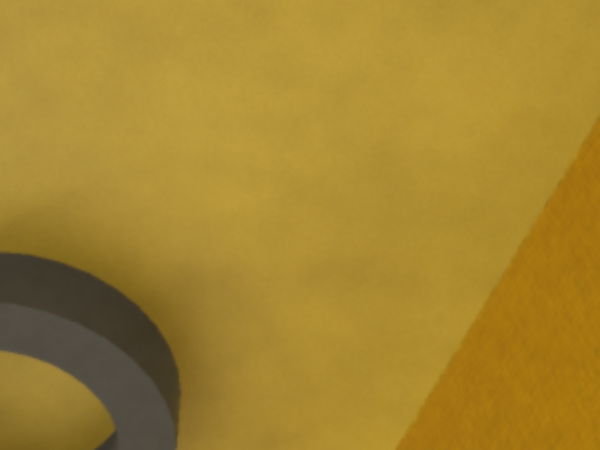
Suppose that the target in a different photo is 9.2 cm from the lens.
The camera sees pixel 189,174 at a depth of 26.4 cm.
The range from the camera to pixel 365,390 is 31.5 cm.
